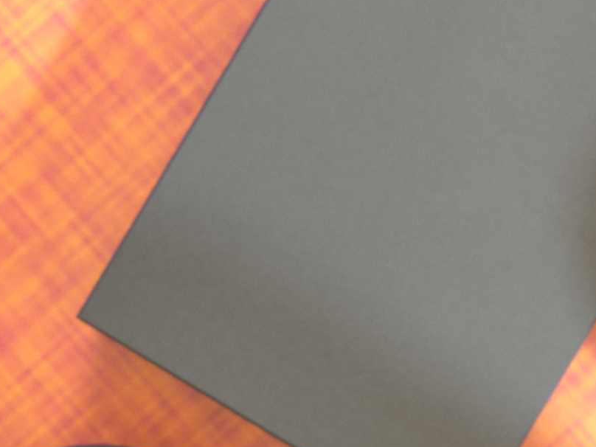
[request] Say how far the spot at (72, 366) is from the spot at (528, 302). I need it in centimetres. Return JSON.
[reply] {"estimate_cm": 11.1}
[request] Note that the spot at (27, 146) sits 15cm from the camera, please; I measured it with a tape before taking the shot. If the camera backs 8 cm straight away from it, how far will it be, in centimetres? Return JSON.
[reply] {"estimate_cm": 23}
